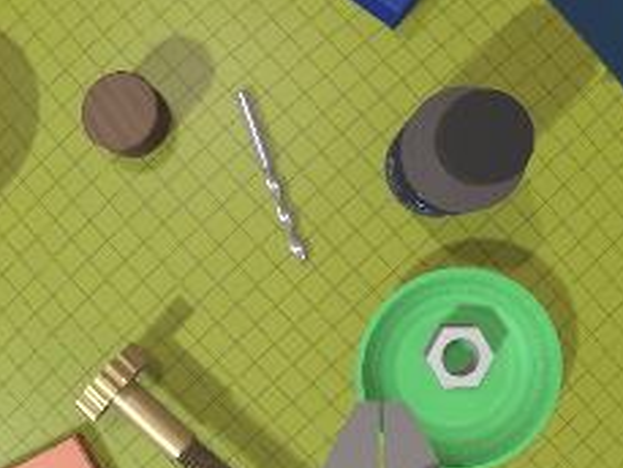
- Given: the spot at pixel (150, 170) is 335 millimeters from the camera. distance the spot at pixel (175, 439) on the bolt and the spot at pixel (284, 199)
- 113 millimeters.
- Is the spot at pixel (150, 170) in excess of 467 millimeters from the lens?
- Nope.
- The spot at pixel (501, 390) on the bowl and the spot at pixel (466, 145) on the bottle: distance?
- 145 millimeters.
